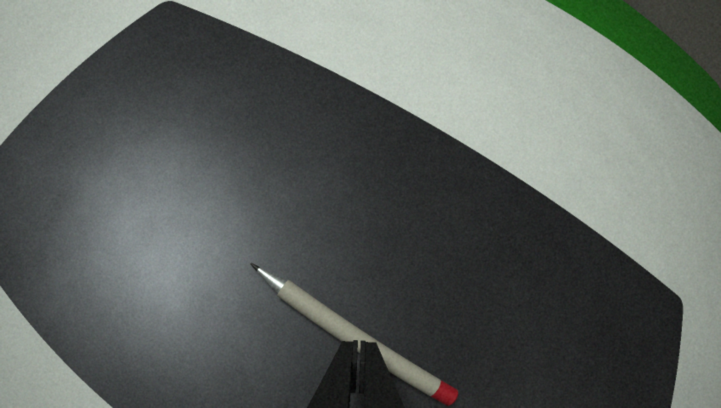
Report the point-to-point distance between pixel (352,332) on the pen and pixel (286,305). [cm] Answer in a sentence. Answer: The 3D distance between pixel (352,332) on the pen and pixel (286,305) comes to 3.3 centimeters.
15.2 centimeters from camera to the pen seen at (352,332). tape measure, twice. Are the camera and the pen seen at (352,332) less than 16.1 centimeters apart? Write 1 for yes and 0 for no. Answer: 1
